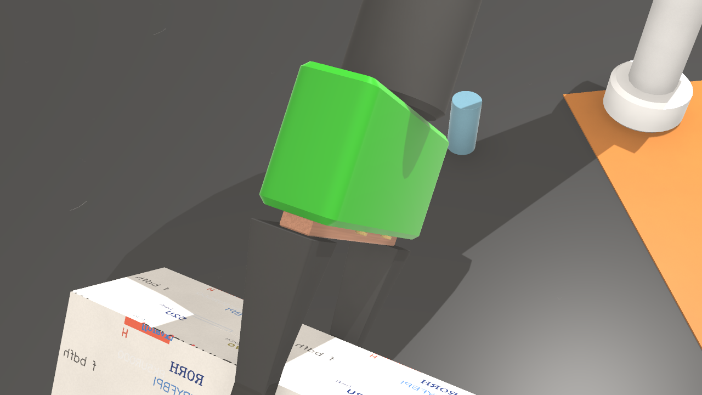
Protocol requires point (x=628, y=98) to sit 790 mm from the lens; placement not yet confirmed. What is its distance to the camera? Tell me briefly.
Roughly 648 mm.
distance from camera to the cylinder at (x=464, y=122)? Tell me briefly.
621 mm.
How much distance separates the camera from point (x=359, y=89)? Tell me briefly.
250 mm.
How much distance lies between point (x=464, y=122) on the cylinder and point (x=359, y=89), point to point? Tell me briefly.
Straight line: 384 mm.
